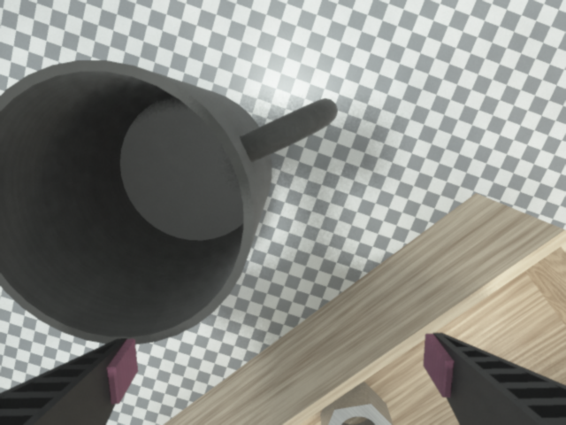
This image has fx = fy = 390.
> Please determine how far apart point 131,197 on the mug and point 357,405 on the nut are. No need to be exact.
18 cm
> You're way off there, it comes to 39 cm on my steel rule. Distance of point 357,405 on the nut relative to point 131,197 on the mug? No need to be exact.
39 cm
